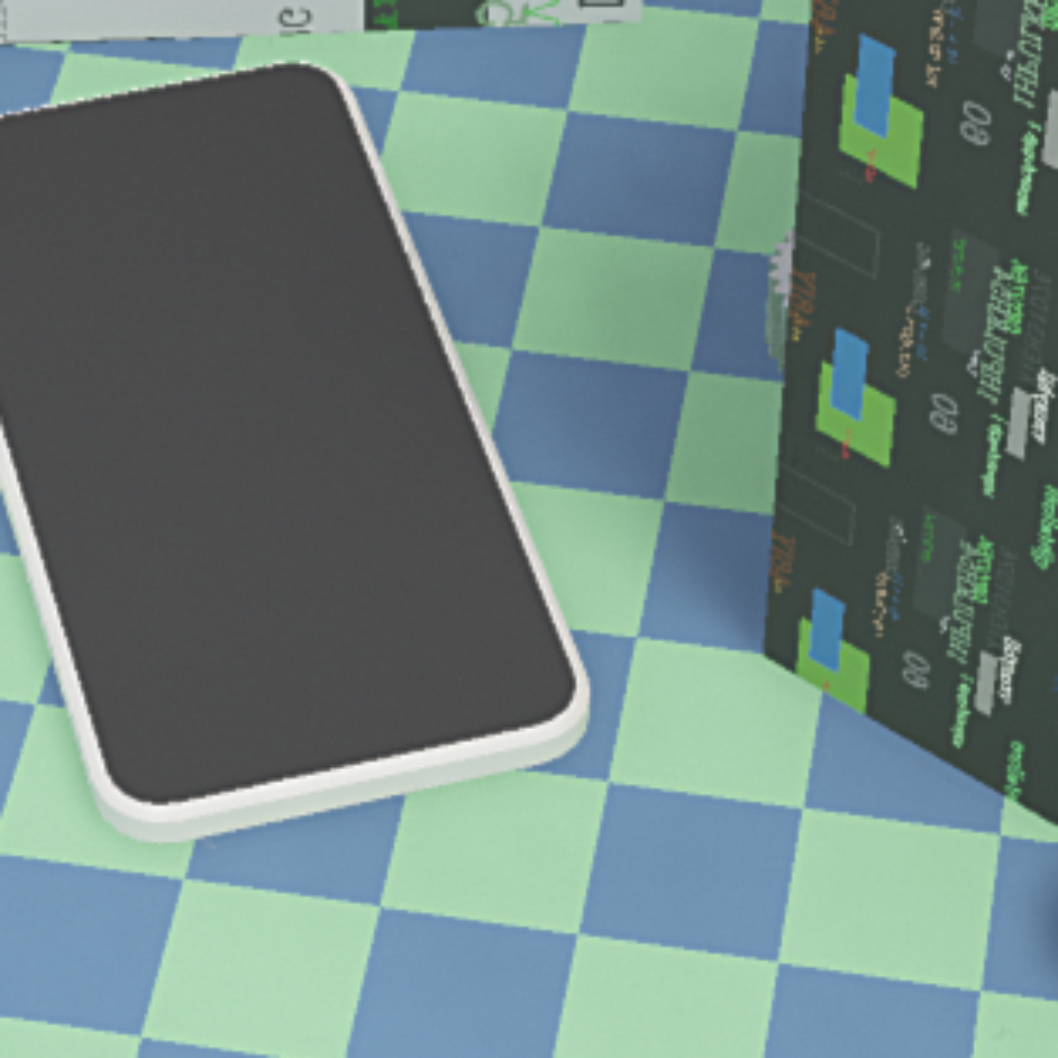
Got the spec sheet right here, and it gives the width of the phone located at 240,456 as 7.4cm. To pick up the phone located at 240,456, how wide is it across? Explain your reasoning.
Actual size ≈ 7.4 cm (from the question)
No estimate is needed, so the answer is 7.4 cm.
